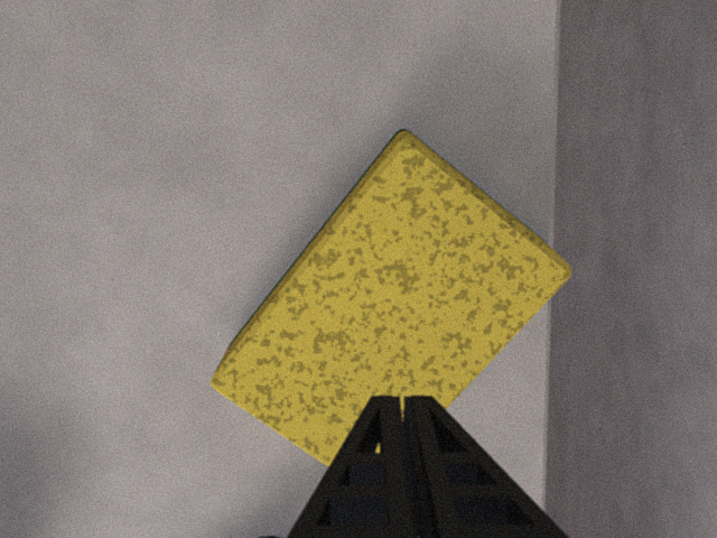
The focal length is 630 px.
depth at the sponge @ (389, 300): 21.2 cm
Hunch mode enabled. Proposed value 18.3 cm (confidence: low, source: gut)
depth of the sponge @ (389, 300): 21.2 cm
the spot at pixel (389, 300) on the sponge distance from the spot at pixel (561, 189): 66.7 cm
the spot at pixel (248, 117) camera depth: 22.7 cm
